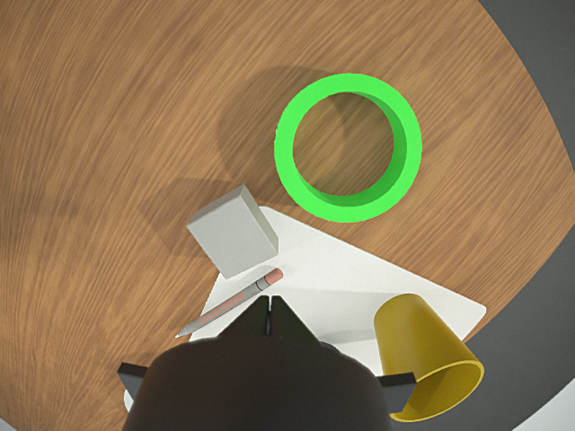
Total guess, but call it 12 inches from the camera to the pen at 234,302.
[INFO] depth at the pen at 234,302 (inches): 9
